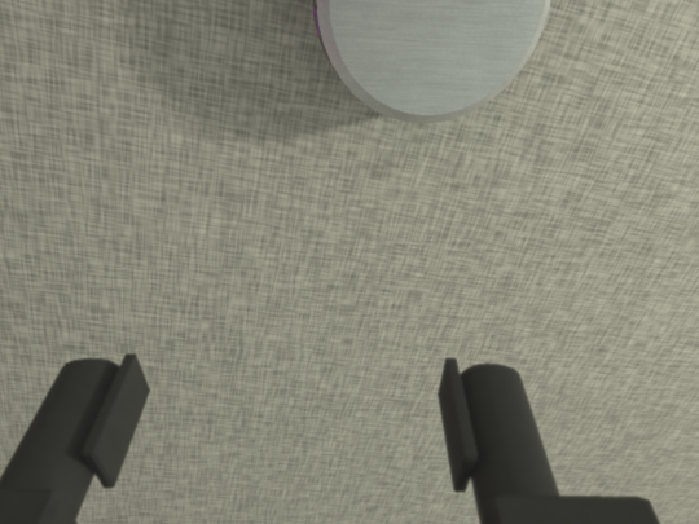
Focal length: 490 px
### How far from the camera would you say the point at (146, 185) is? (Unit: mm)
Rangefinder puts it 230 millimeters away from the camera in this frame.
230 millimeters

